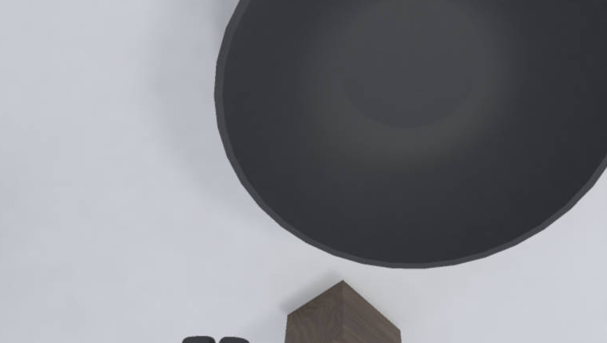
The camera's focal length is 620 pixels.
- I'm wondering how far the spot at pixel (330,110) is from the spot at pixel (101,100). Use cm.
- 10.1 centimeters.
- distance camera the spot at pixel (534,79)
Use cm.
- 24.6 centimeters.
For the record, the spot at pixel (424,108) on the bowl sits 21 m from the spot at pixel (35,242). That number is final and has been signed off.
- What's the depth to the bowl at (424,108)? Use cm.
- 26.5 centimeters.
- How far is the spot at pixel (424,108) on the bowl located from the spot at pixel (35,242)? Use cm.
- It looks closer to 20.8 centimeters, so I'd double-check that 21 m.
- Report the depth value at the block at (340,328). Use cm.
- 29.7 centimeters.
